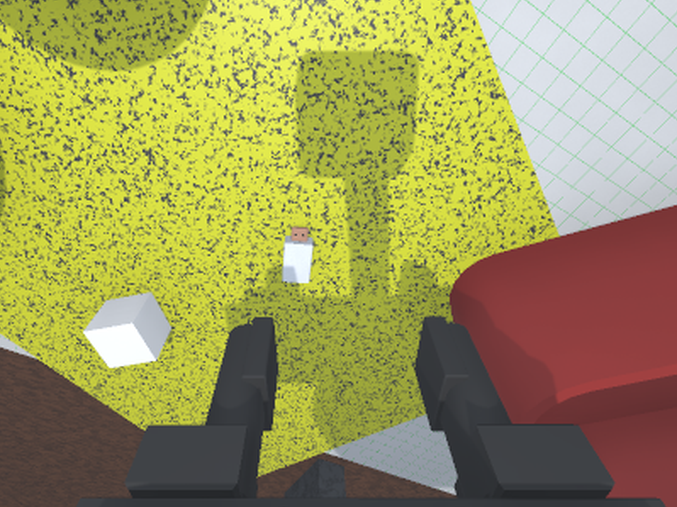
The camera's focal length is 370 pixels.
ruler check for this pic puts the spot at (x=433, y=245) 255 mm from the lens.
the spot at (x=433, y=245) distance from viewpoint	255 mm
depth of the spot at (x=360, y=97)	202 mm
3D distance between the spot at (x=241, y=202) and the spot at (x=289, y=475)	2605 mm
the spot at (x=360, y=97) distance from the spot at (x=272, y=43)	53 mm
